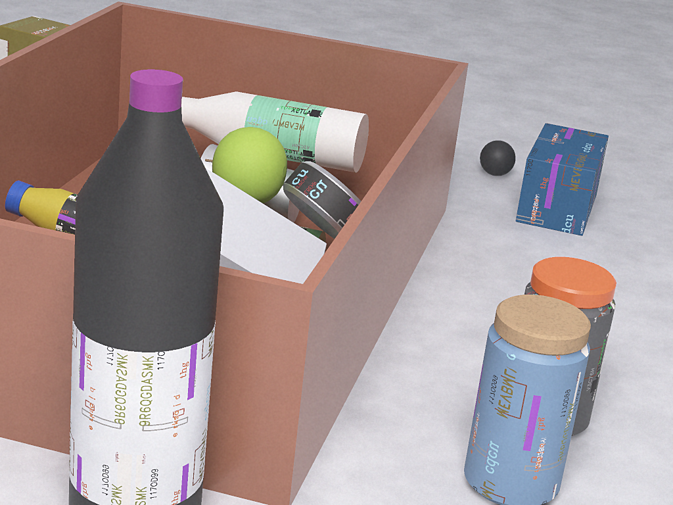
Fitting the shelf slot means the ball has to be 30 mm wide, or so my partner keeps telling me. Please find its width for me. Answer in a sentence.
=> The width across the ball works out to 42 mm.
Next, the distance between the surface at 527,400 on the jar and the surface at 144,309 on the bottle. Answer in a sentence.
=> The vector from the surface at 527,400 on the jar to the surface at 144,309 on the bottle has a length of 286 mm.
